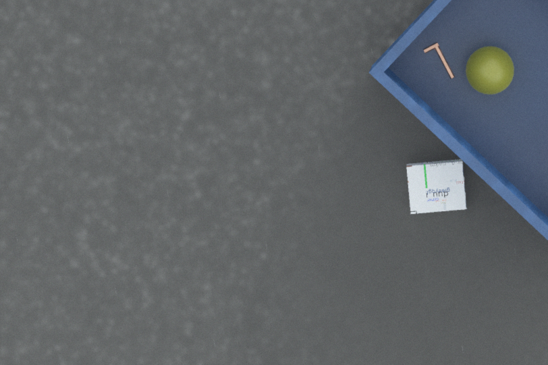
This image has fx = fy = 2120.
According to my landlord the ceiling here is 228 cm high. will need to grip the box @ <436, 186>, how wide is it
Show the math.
Distance ≈ 294.5 cm
Edge pixels: (408, 189), (463, 184)
Span in pixels = √((463 - 408)² + (189 - 184)²) = 55 px
Actual span = distance × span in pixels / focal length = 294.5 × 55 / 2120 = 7.6 cm
